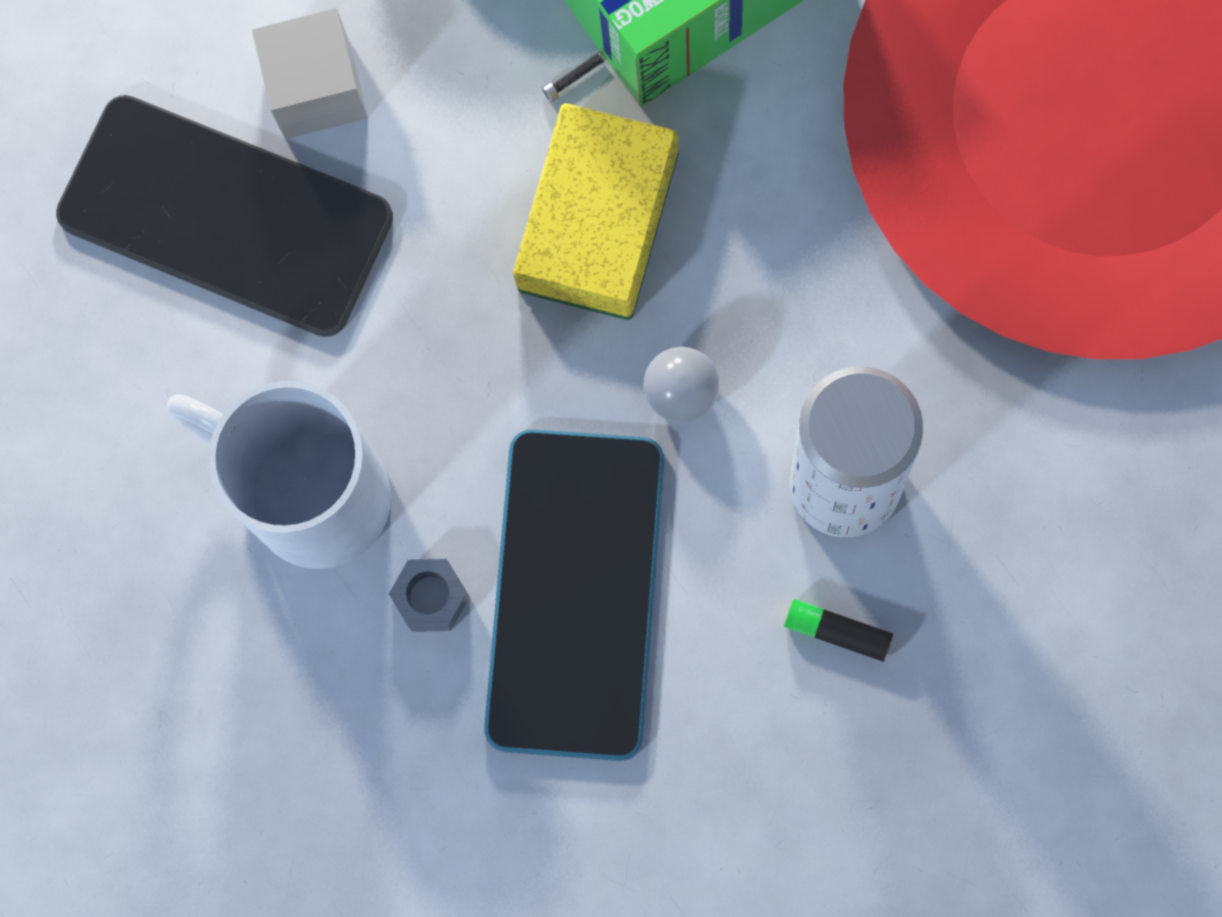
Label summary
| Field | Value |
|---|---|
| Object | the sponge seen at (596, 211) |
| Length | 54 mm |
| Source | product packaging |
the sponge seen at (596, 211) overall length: 54 mm.
